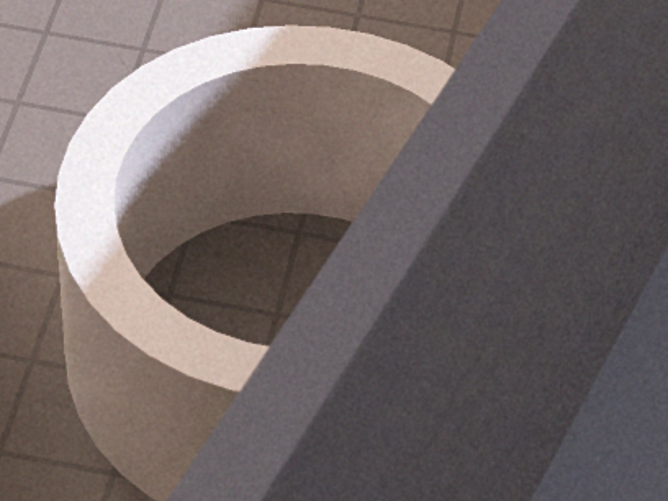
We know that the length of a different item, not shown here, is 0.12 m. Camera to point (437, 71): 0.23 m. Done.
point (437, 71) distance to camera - 0.23 m
